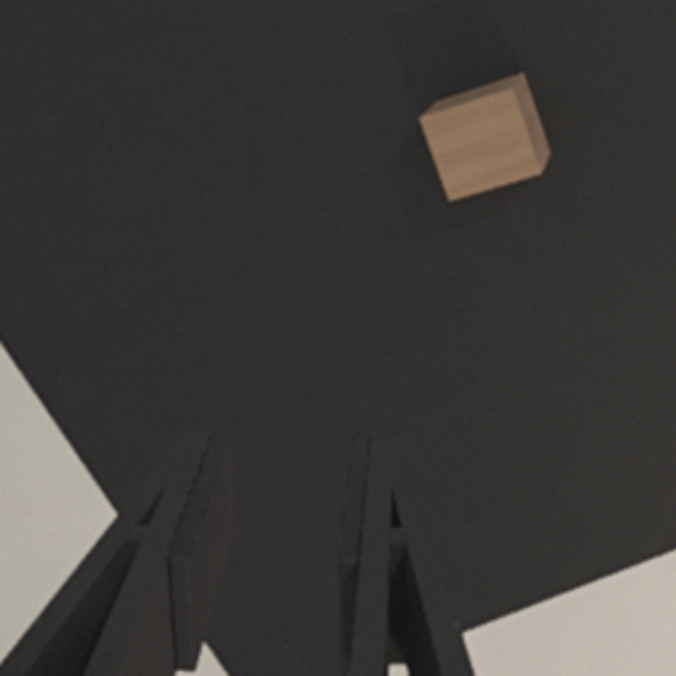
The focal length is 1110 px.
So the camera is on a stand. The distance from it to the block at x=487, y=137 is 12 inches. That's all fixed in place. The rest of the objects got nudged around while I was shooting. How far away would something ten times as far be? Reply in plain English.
It works out to 120 inches.
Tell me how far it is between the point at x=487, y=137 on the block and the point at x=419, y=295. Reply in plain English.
I get 2.7 inches.
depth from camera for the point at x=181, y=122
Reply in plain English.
The depth is 14 inches.
